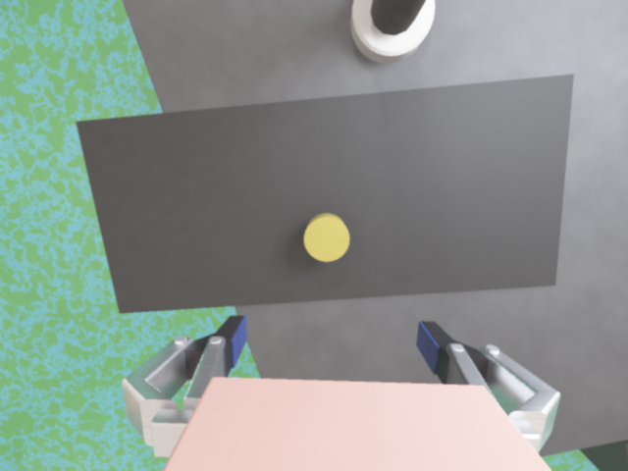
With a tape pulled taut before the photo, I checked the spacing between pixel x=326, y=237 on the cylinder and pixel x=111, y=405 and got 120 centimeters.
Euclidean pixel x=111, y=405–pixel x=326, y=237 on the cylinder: 120 centimeters
